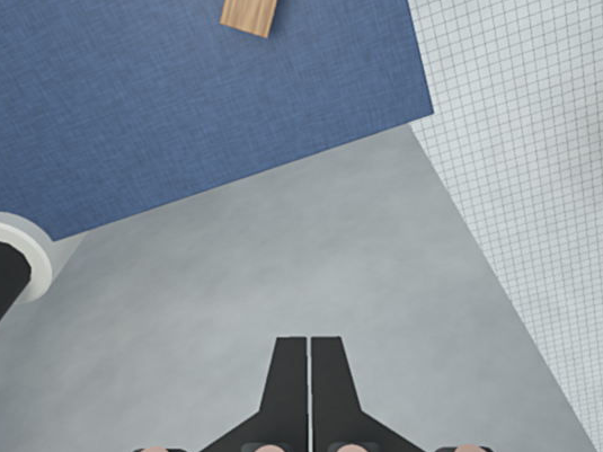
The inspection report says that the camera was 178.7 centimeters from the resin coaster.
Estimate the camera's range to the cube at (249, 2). Roughly 33.4 centimeters.
